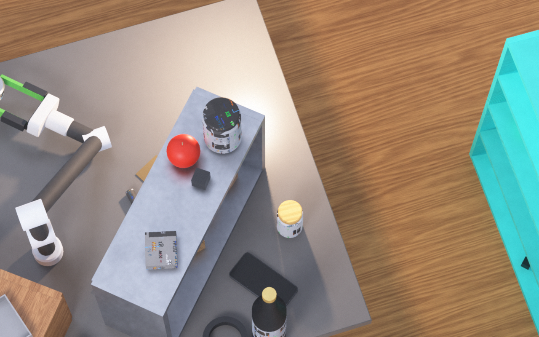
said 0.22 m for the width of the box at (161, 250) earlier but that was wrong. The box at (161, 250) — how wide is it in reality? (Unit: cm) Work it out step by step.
Distance ≈ 304.4 cm
Opposite edges: (145, 250), (177, 249)
Span in pixels = √((177 - 145)² + (250 - 249)²) = 32 px
Focal length ≈ 1440 px
Actual span = distance × span in pixels / focal length = 304.4 × 32 / 1440 = 6.8 cm
